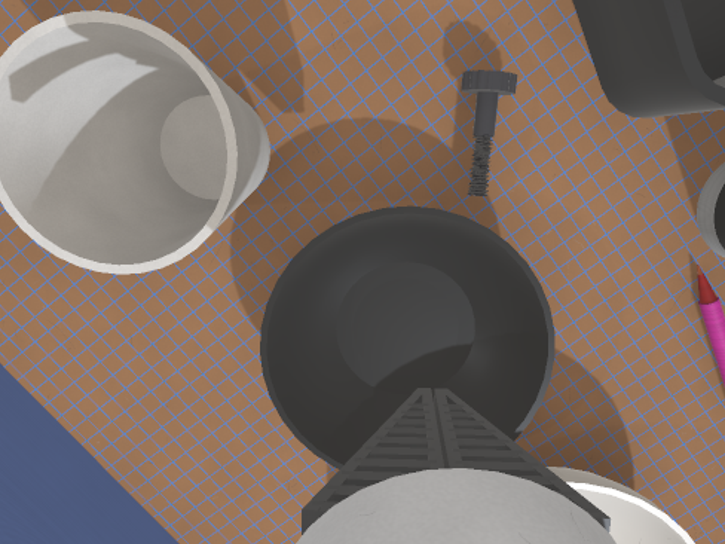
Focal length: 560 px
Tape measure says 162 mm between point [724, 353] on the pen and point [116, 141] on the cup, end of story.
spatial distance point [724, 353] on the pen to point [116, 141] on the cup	162 mm
